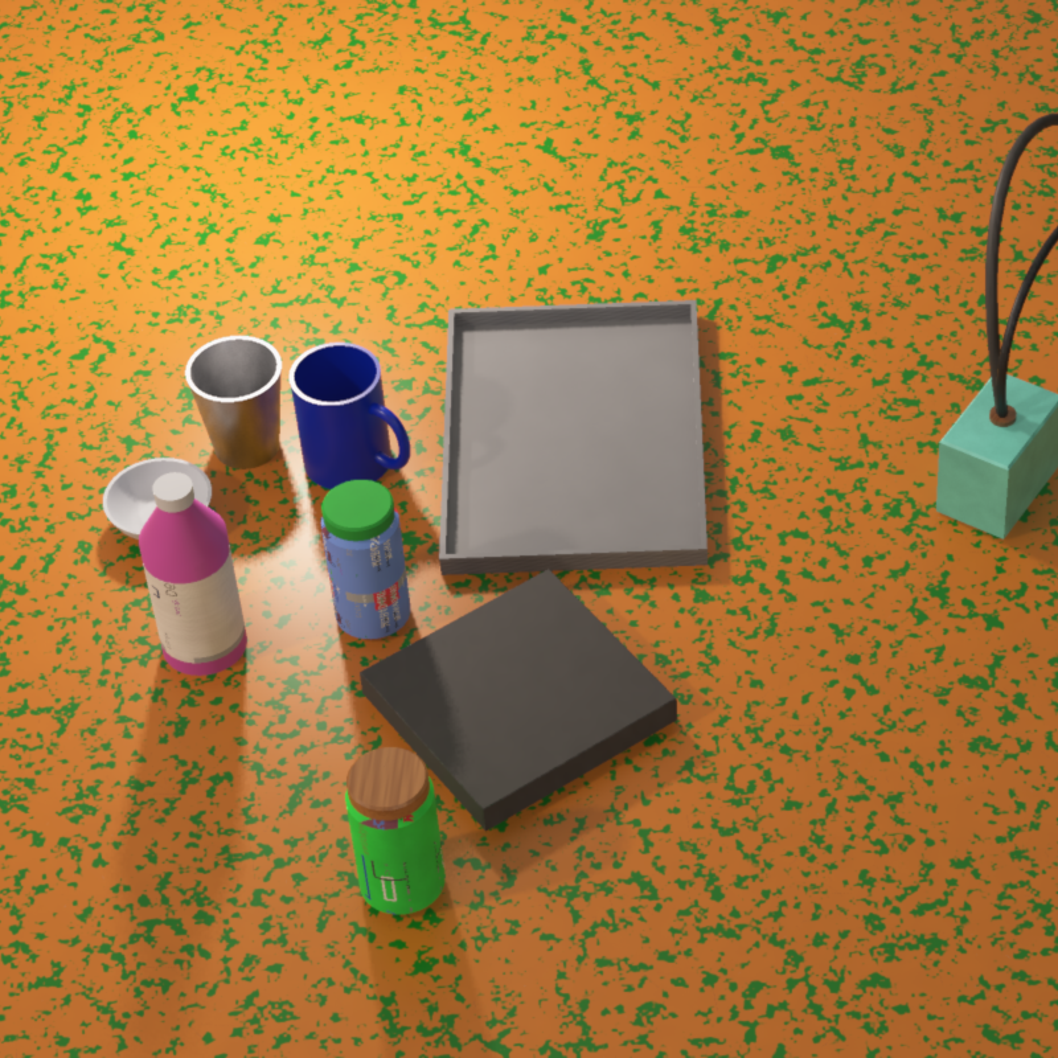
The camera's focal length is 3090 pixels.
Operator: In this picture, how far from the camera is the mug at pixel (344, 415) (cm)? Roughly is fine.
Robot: 253 cm
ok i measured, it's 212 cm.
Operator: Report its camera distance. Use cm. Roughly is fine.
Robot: 212 cm
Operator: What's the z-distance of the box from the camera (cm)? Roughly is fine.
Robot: 200 cm
